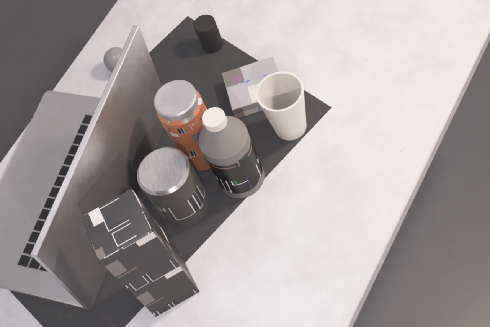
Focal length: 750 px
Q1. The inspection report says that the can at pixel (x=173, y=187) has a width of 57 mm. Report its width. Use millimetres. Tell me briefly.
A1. Based on your figure, 57 mm.

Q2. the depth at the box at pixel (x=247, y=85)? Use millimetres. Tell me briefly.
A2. Depth: 916 mm.

